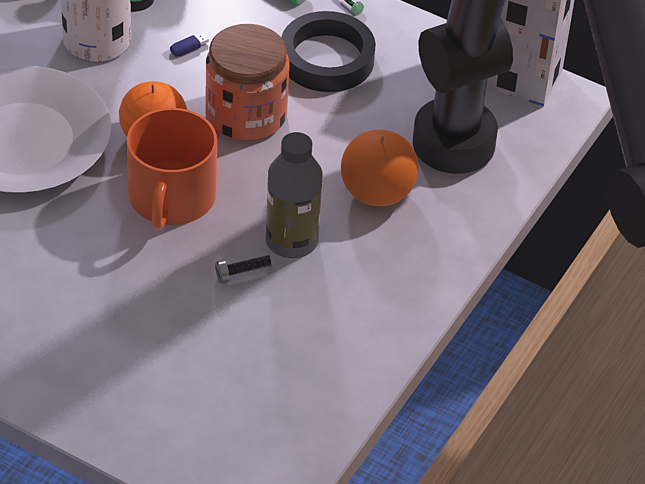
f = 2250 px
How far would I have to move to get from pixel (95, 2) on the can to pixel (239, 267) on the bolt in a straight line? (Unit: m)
About 0.35 m.
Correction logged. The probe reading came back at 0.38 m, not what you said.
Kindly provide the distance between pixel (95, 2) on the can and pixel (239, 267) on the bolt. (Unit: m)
0.38 m.
